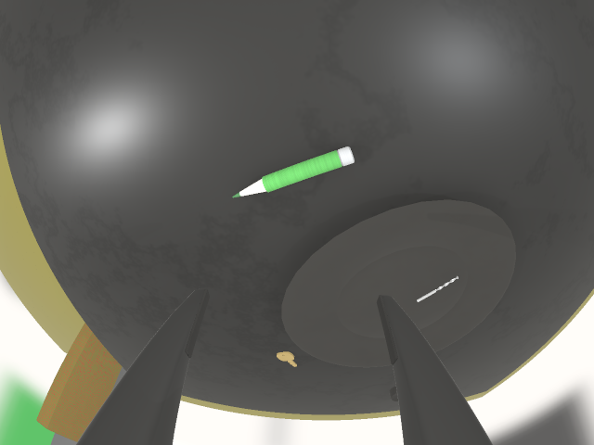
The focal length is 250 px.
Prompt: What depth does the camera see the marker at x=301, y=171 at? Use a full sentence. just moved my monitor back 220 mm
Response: Along the camera's viewing axis, the marker at x=301, y=171 is 169 mm out.

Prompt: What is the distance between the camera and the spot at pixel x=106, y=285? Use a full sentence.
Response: The distance from the camera to the spot at pixel x=106, y=285 is 274 mm.

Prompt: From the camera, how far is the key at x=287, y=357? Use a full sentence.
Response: The camera depth at the key at x=287, y=357 is 329 mm.

